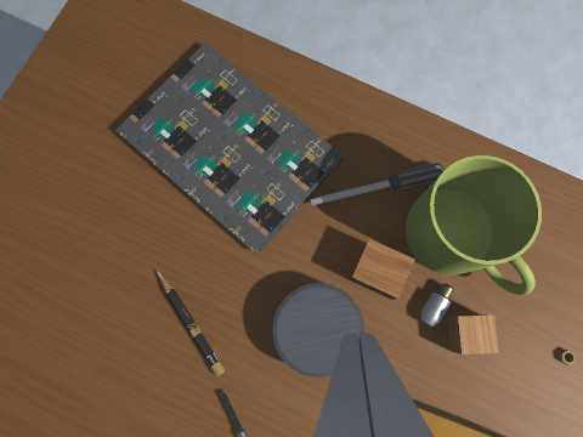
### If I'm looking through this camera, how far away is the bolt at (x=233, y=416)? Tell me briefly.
Its depth is about 438 mm.

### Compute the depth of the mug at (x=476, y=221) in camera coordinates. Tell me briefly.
The mug at (x=476, y=221) sits about 467 mm away.

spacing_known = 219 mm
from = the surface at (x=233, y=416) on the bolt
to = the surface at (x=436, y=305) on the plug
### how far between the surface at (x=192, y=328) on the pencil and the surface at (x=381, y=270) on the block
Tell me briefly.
191 mm

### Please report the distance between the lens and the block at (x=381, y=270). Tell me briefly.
It's 427 mm away.

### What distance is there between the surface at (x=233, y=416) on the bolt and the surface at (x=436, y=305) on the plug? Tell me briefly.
The answer is 219 mm.

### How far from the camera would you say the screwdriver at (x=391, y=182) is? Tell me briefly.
467 mm from the camera.

